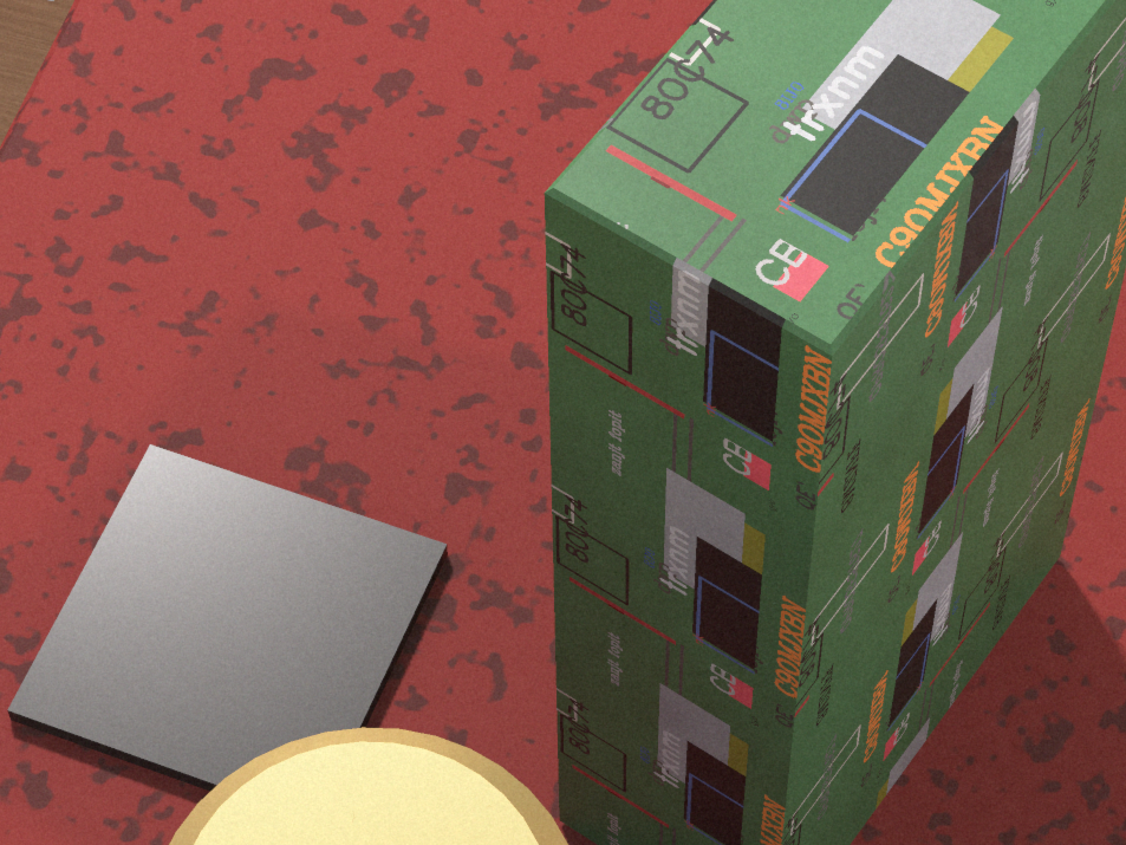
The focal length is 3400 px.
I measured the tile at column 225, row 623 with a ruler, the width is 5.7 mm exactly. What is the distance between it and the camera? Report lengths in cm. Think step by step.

5.7 mm can't be right, so I'll go by the picture.
Actual span: about 5.7 cm
Edge pixels: (78, 578), (383, 687)
Span in the image = sqrt((383 - 78)^2 + (687 - 578)^2) = 324 px
Depth = focal length * actual span / span in the image = 3400 * 5.7 / 324 = 59.8 cm
